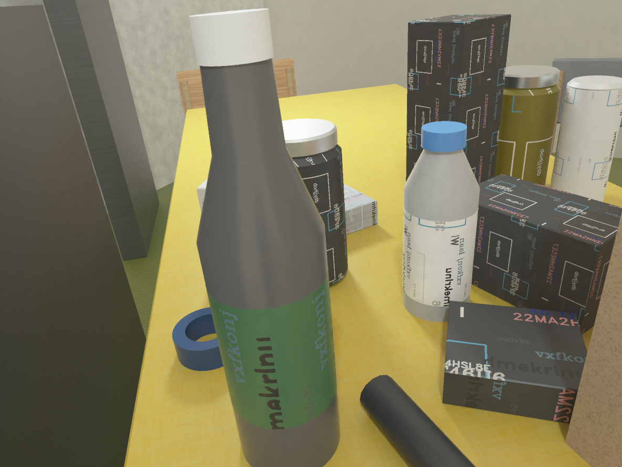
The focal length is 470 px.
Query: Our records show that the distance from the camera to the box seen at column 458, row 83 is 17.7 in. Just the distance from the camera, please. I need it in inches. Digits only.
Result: 17.7
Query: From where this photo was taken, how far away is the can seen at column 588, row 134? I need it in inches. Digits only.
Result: 18.3
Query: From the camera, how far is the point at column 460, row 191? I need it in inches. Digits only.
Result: 12.5
